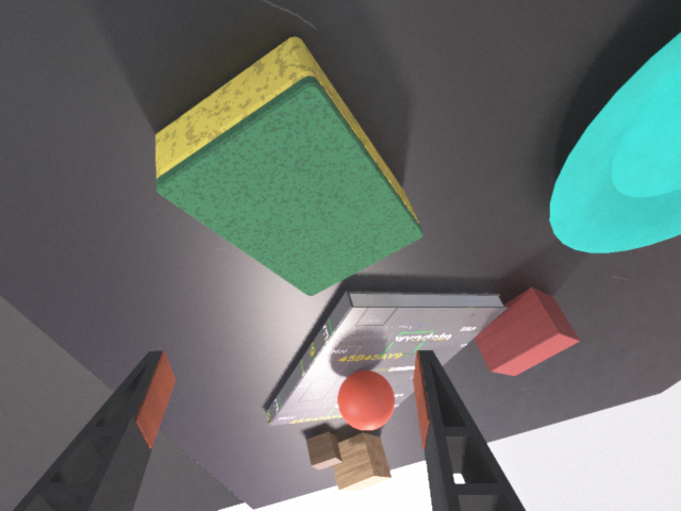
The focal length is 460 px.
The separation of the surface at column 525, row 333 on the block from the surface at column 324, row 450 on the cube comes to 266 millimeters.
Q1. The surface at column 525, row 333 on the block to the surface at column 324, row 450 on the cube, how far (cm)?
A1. 26.6

